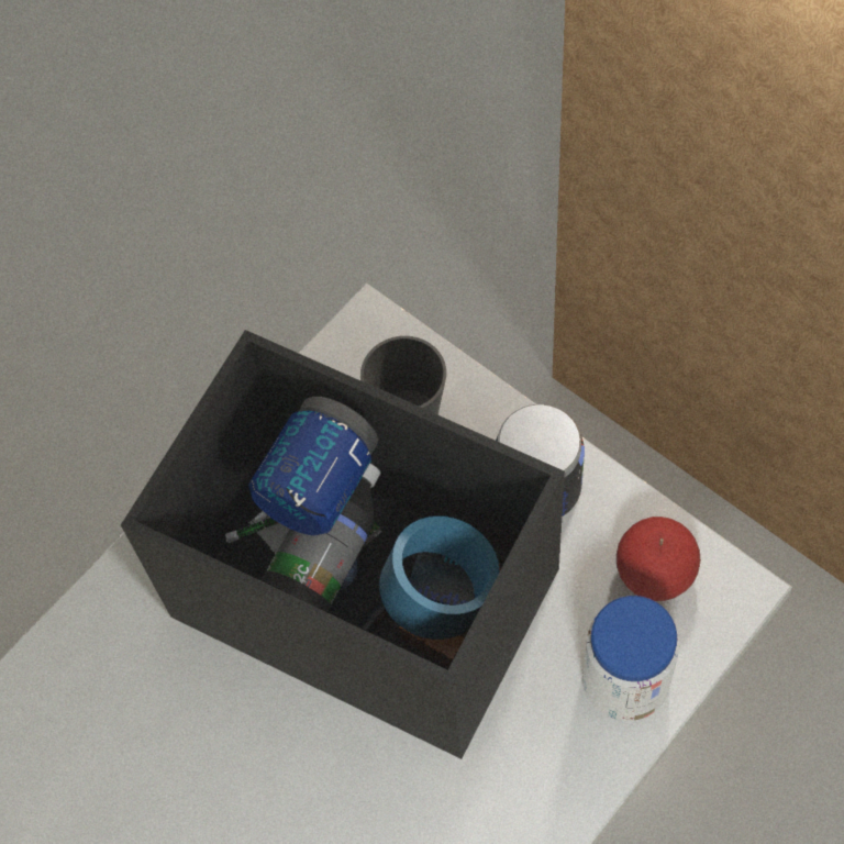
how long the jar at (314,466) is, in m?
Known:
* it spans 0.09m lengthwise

It's 0.09m long.

